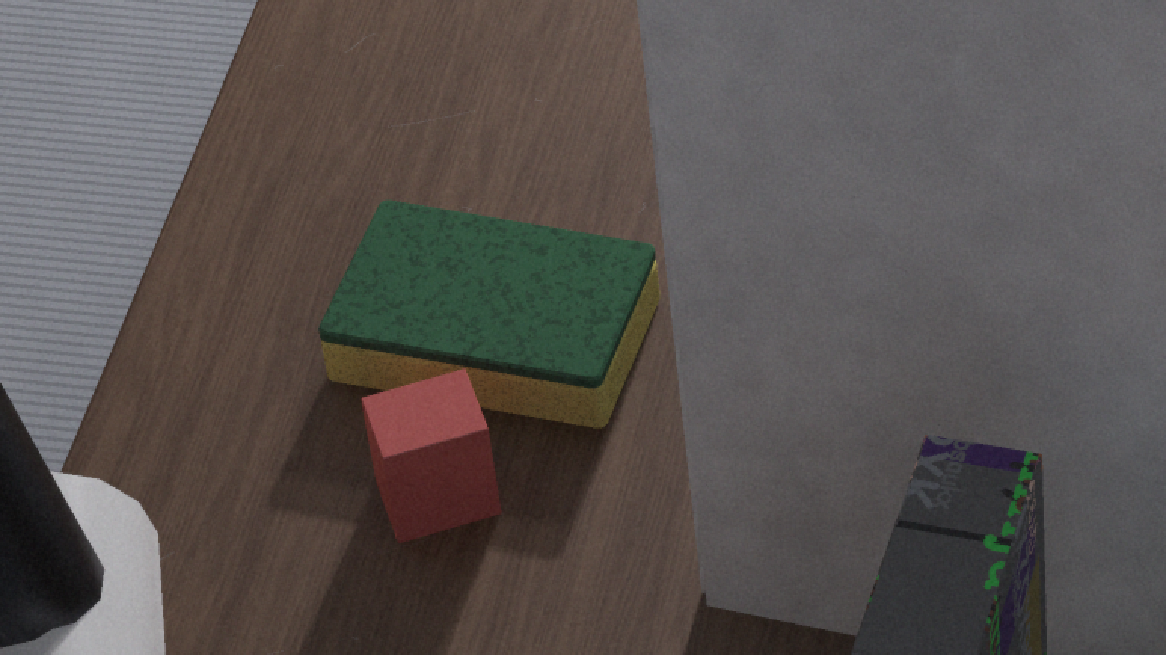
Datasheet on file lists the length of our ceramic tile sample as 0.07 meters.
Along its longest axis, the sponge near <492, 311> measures 0.11 meters.
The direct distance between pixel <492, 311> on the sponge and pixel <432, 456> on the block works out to 0.08 meters.
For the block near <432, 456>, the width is 0.04 meters.
